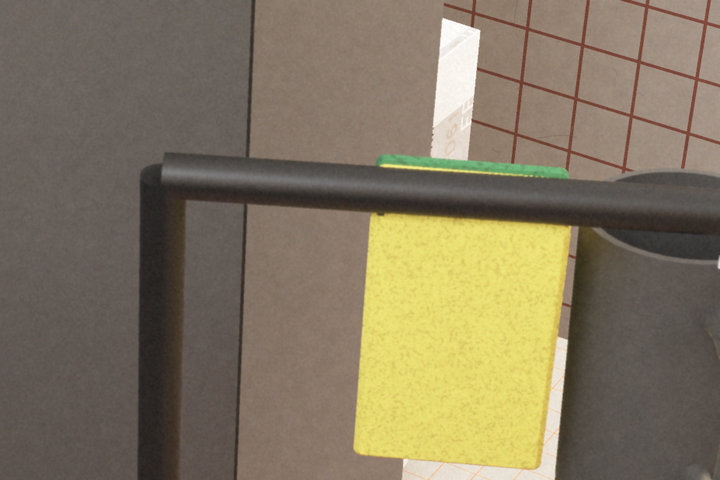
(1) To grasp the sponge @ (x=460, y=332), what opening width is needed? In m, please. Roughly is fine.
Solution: ~0.06 metres
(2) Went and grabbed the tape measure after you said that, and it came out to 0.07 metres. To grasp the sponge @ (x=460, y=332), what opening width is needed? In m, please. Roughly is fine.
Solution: 0.07 metres
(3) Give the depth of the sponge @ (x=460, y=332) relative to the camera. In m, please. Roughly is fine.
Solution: ~0.85 metres
